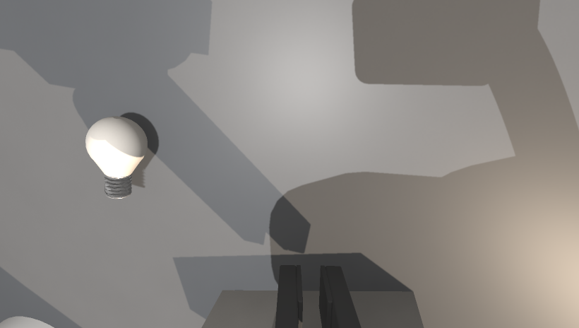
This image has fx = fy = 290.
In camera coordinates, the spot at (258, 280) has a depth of 16 centimetres.
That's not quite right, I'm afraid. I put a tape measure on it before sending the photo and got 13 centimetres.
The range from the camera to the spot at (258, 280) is 13 centimetres.
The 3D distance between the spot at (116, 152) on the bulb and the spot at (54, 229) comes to 8.3 centimetres.
